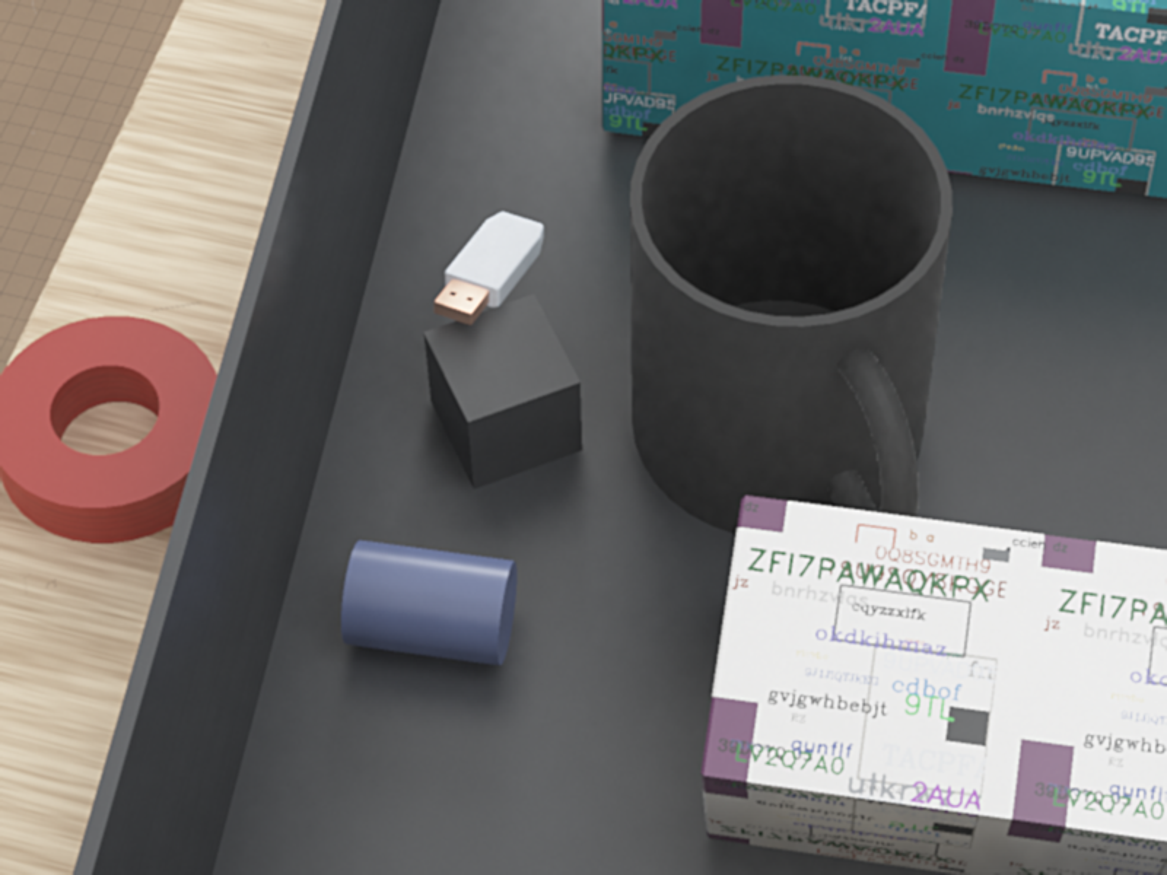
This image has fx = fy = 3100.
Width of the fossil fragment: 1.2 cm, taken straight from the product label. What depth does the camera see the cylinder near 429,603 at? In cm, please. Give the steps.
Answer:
Physical size: about 2.8 cm
Edge pixels: (421, 654), (435, 552)
Apparent size = sqrt((435 - 421)^2 + (654 - 552)^2) = 103 px
Distance = focal length * physical size / apparent size = 3100 * 2.8 / 103 = 84.3 cm
